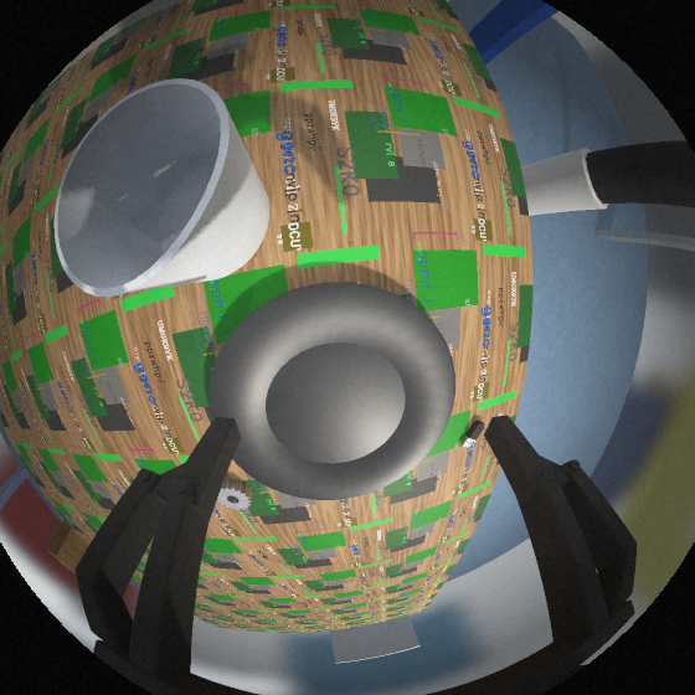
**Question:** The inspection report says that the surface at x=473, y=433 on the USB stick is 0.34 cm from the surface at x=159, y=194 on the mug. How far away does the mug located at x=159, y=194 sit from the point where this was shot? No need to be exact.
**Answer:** 0.11 m

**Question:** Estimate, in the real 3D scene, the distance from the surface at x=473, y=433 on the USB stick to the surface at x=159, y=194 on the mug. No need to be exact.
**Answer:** Roughly 0.34 m. The 0.34 cm figure must have the wrong number or unit.

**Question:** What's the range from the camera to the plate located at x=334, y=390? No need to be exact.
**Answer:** 0.19 m

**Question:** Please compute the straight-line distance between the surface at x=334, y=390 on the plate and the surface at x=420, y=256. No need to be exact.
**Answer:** 0.12 m

